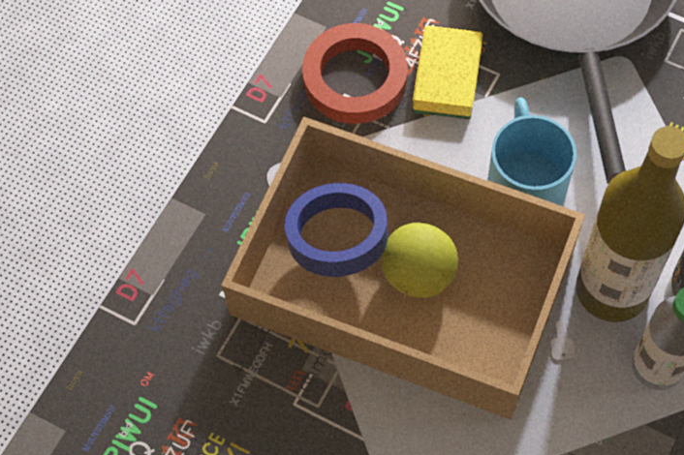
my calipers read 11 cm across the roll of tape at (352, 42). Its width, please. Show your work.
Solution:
Real size ≈ 11.0 cm (your figure)
There's nothing to calculate: the width is 11.0 cm.
